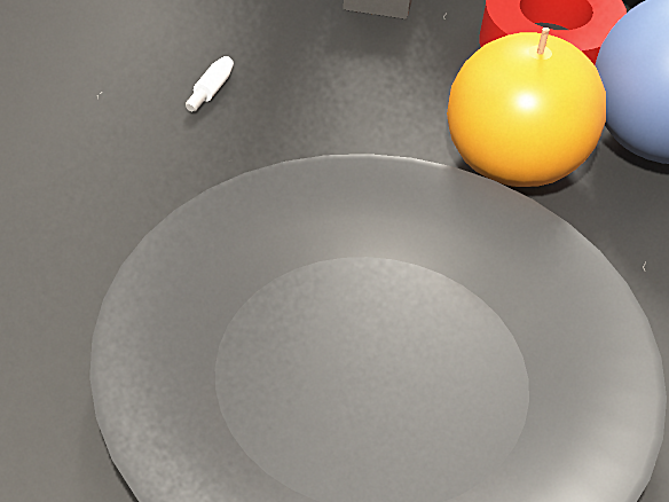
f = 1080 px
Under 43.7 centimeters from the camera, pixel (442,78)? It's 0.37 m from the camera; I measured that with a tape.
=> yes
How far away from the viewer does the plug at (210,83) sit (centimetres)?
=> around 35.2 centimeters
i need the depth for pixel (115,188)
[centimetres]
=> around 32.7 centimeters
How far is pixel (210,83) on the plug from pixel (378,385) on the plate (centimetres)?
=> around 12.6 centimeters
